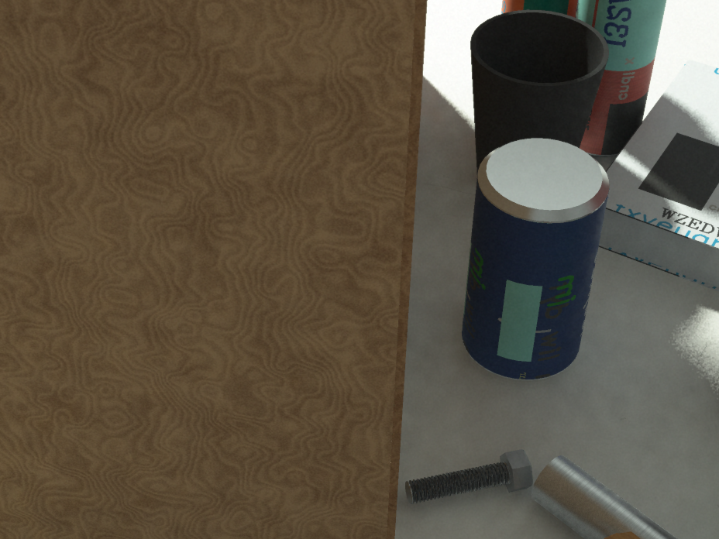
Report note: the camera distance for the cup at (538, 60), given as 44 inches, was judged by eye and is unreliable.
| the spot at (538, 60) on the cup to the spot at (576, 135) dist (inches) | 2.5 |
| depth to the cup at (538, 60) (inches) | 32.9 |
